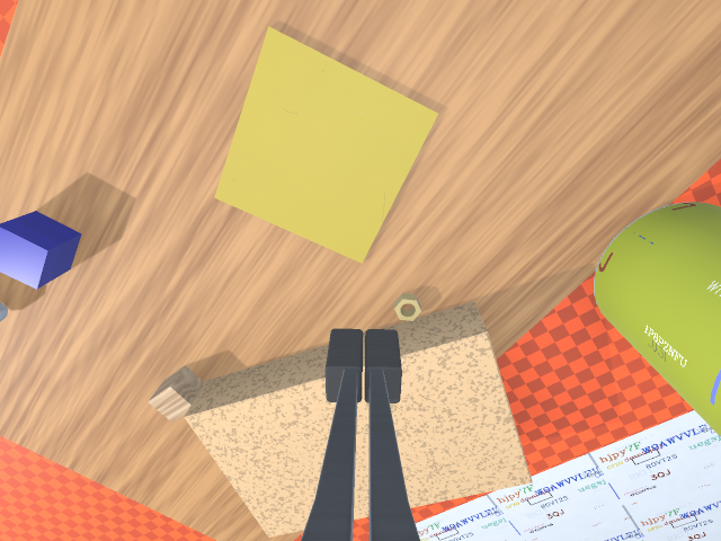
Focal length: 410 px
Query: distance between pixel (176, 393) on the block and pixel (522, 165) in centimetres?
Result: Estimated: 22.2 centimeters.
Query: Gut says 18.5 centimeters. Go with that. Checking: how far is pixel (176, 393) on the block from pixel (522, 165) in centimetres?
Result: My estimate is 22.2 centimeters.
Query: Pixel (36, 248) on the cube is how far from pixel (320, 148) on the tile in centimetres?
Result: 14.4 centimeters or so.
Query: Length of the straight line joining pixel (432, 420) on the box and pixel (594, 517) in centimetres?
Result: Around 170.2 centimeters, point to point.
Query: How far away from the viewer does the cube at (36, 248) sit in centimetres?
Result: Roughly 19.7 centimeters.
